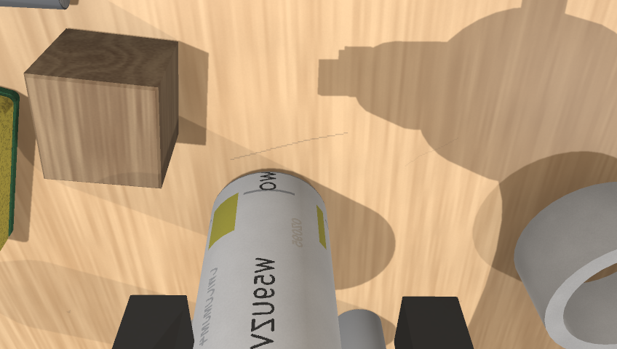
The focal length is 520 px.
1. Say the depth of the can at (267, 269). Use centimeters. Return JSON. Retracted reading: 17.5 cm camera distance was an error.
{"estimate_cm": 22}
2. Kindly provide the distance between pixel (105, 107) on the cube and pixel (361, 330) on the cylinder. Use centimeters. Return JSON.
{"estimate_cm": 22.1}
